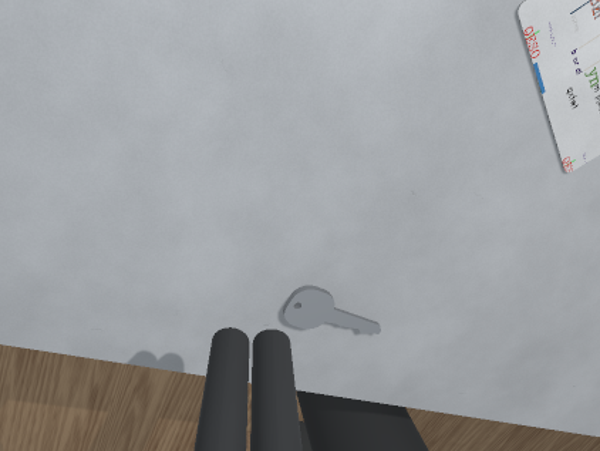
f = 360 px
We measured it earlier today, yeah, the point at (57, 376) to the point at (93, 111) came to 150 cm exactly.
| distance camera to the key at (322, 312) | 23.9 cm |
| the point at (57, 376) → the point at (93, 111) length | 150 cm |
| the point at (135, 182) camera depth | 17 cm |
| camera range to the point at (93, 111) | 14.8 cm |
